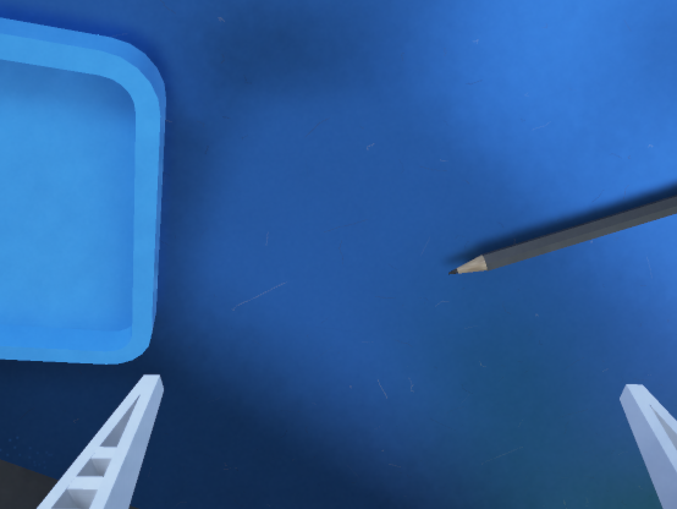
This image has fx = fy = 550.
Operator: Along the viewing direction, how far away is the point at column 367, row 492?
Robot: 332 millimeters.
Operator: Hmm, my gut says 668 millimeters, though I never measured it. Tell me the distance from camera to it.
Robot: 332 millimeters.
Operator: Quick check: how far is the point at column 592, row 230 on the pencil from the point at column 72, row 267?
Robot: 208 millimeters.
